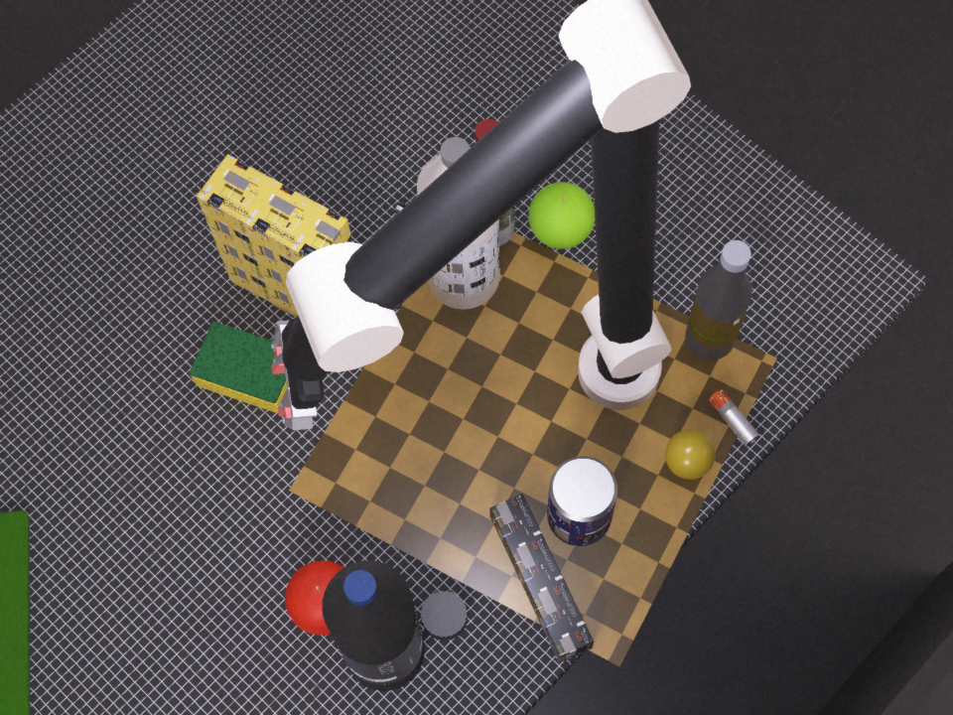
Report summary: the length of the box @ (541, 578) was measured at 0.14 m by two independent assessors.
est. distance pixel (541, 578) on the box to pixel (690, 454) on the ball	0.16 m
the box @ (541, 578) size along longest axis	0.14 m
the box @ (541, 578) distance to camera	1.27 m
